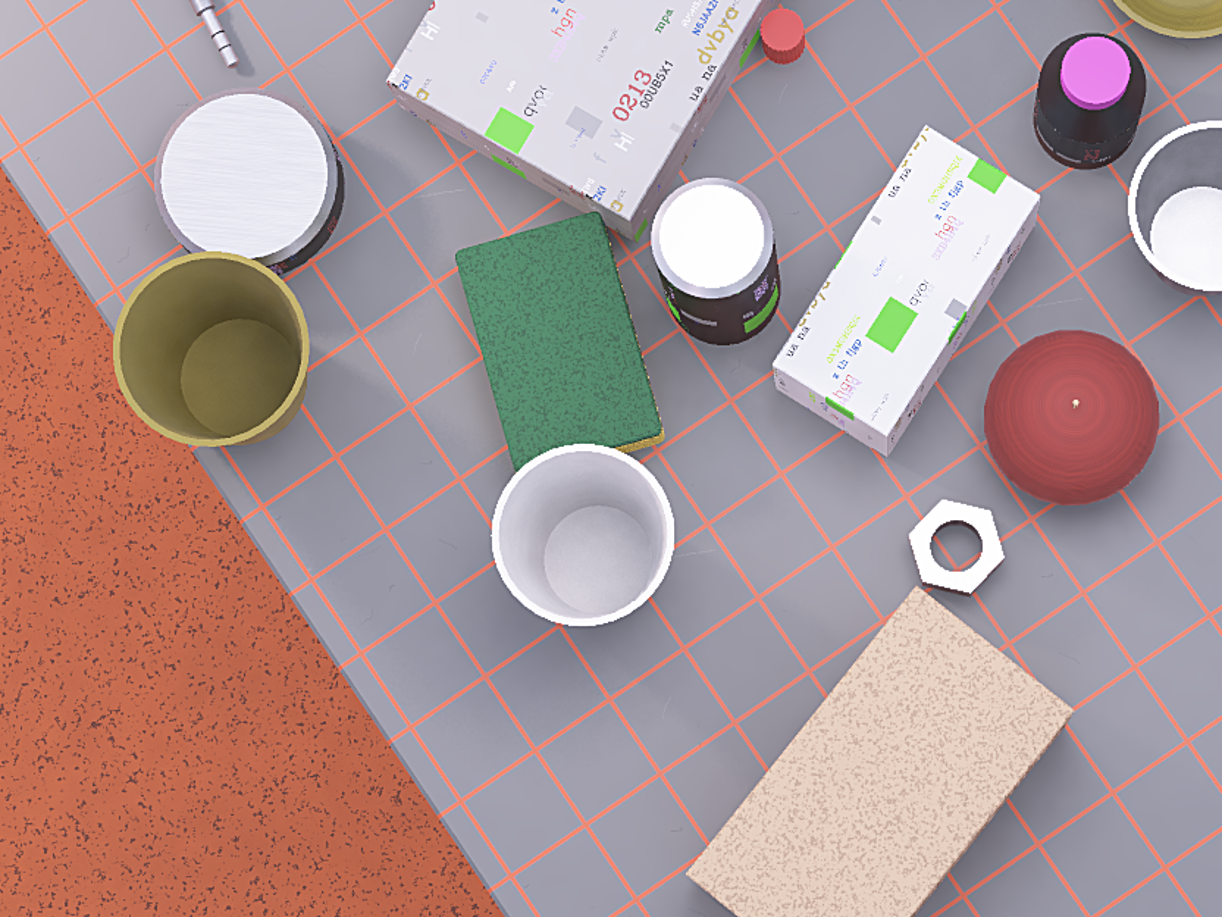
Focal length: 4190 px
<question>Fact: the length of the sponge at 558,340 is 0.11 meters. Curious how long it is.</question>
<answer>0.11 meters</answer>
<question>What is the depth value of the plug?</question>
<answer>2.12 meters</answer>
